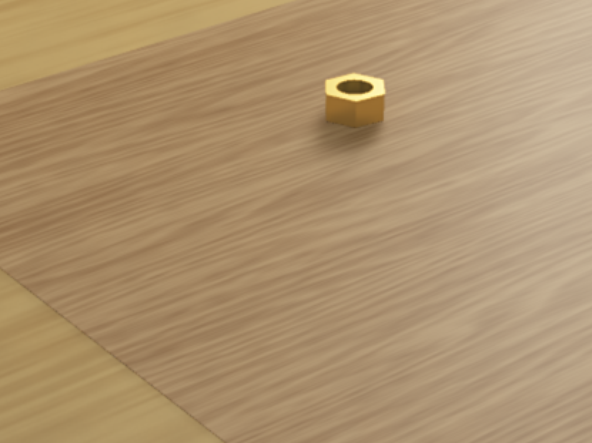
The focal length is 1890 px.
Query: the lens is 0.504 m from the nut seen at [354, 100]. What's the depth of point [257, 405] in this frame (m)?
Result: Depth: 0.392 m.
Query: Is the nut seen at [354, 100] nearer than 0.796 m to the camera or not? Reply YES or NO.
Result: YES
